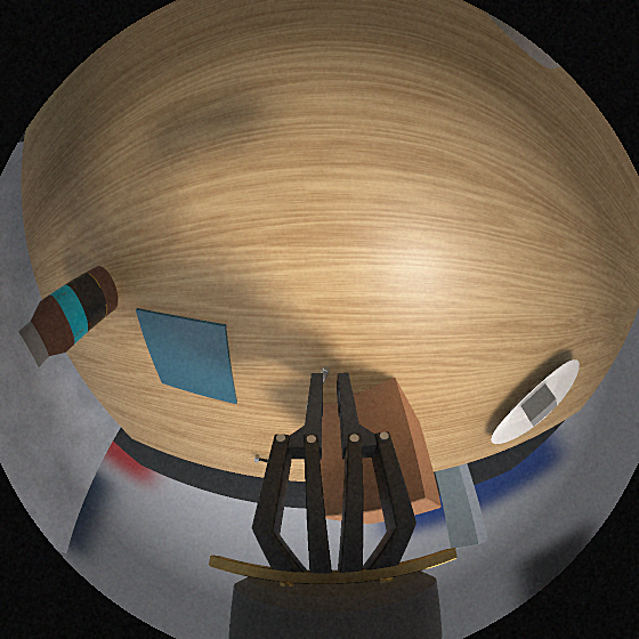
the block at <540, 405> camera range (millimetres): 159
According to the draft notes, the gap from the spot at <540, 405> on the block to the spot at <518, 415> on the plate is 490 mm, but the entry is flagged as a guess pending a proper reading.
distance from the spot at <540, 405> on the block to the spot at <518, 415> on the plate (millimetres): 52
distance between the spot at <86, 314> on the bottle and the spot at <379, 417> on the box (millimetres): 229
